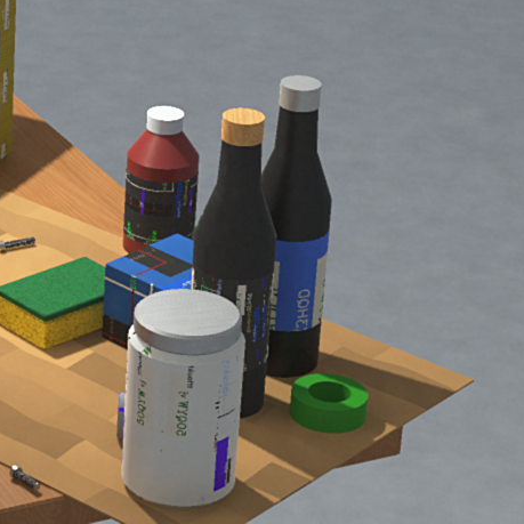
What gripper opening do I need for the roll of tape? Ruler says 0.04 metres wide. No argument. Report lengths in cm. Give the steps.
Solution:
Actual span ~ 4.0 cm (given)
So the width is 4.0 cm.
